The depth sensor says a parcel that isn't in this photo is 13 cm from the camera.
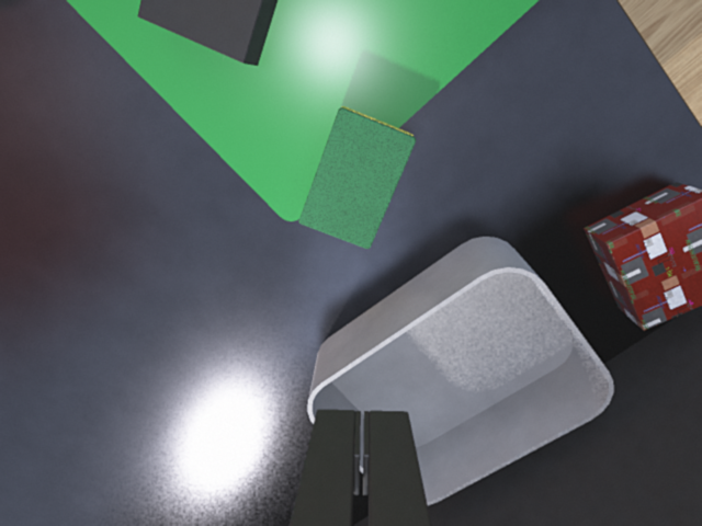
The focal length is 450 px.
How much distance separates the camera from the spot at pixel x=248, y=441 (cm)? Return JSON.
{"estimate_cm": 52.3}

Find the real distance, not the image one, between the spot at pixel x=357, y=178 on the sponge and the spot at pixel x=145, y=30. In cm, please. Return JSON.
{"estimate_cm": 21}

